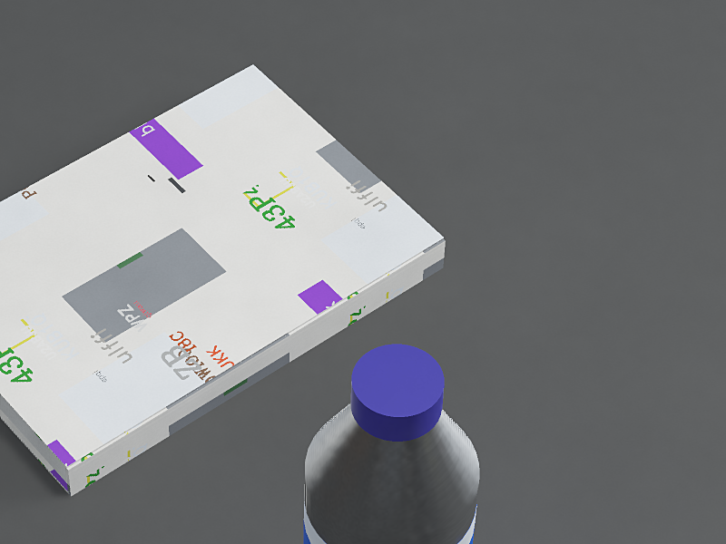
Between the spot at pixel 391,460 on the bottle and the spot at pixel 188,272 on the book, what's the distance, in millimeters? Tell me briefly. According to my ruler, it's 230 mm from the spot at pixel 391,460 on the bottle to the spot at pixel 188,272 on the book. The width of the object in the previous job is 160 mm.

230 mm

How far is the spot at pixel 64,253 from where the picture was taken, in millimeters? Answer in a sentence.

That's 1012 mm.

